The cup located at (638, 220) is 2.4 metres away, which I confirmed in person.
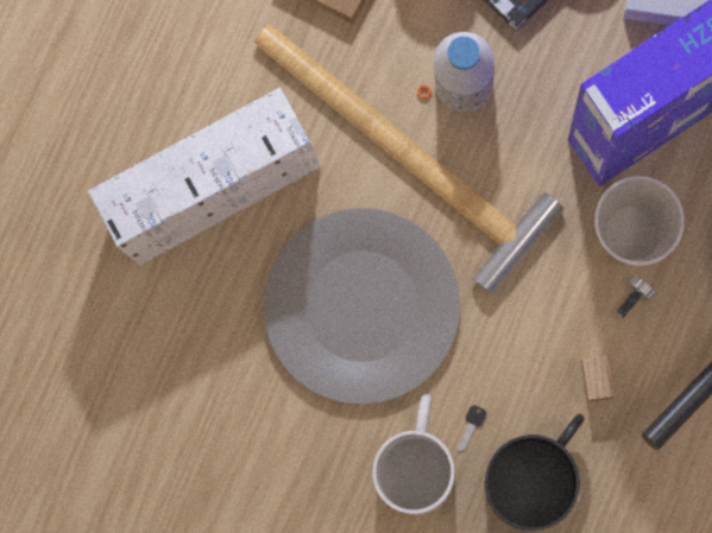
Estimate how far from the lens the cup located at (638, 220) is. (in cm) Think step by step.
Depth = 240.0 cm, as given
There's nothing to calculate: the depth is 240.0 cm.
